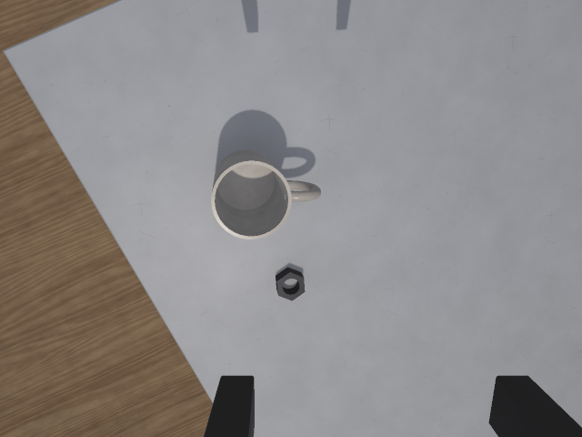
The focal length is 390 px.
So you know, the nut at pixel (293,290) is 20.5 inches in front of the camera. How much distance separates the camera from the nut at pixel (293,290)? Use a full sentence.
In camera coordinates, the nut at pixel (293,290) has a depth of 20.5 inches.

